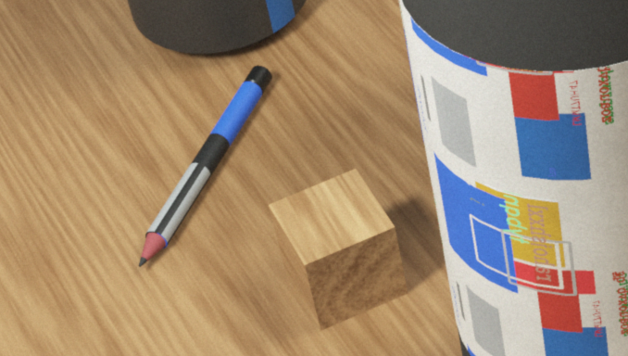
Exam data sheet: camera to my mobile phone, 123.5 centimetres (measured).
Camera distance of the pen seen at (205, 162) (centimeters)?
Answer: 61 cm.
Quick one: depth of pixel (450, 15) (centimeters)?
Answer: 40 cm.
